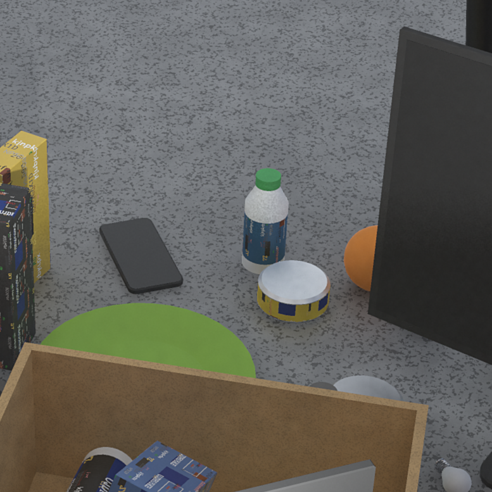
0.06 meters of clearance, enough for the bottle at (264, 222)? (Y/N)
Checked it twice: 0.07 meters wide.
N
